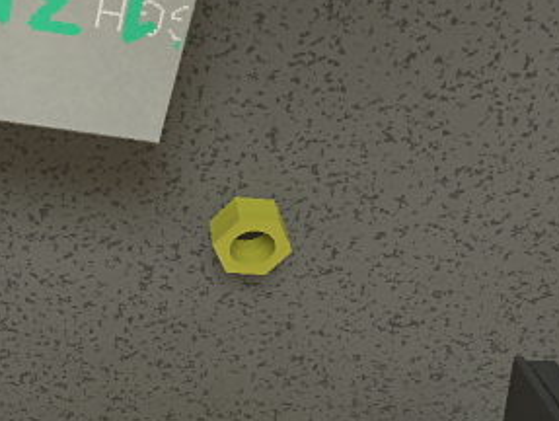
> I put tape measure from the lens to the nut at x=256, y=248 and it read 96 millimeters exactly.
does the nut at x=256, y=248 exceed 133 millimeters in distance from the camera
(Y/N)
N.
